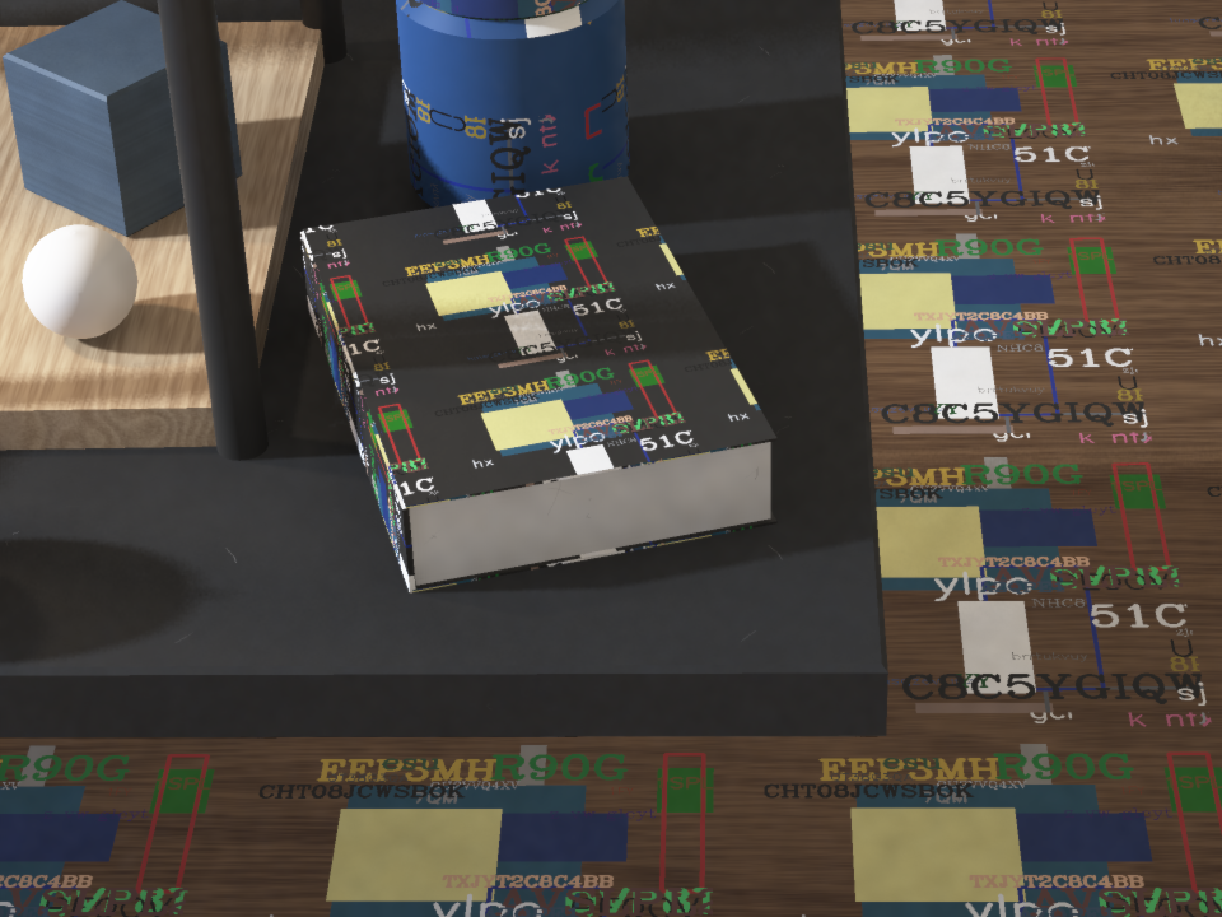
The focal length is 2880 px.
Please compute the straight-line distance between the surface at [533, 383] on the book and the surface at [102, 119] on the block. Approx. 21.8 cm
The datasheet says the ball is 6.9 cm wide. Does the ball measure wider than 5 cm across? Yes
